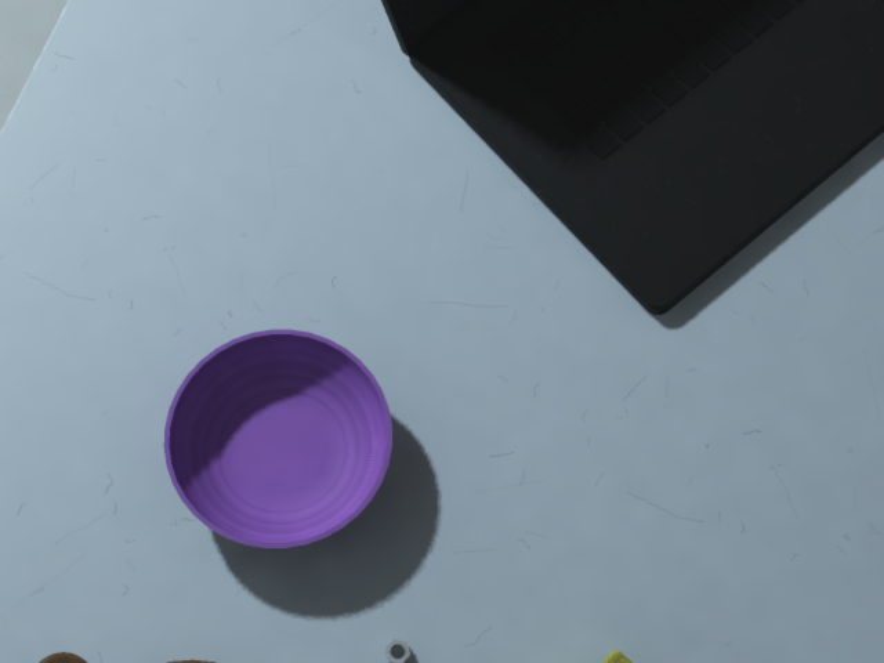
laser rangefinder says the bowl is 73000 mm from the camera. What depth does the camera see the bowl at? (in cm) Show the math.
73000 mm can't be right, so I'll go by the picture.
Actual size ≈ 13.0 cm
Opposite edges: (165, 439), (391, 439)
Size in the image = 391 - 165 = 226 px
Focal length ≈ 1820 px
Distance from the camera = focal length * actual size / size in the image = 1820 * 13.0 / 226 = 104.7 cm
